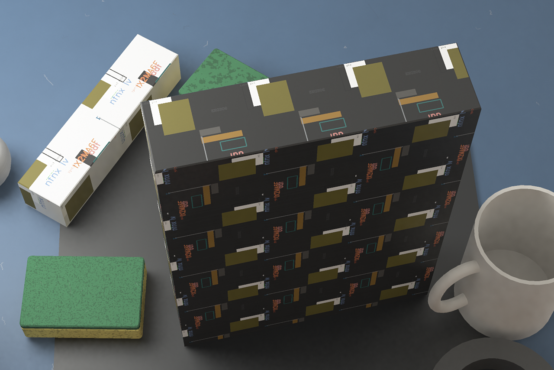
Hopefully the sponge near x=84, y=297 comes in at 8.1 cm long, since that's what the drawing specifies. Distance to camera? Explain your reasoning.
True size ≈ 9.9 cm
Edge pixels: (23, 296), (144, 297)
Apparent size = √((144 − 23)² + (297 − 296)²) = 121 px
Focal length ≈ 1170 px
Depth = focal length × true size ÷ apparent size = 1170 × 9.9 ÷ 121 = 95.7 cm
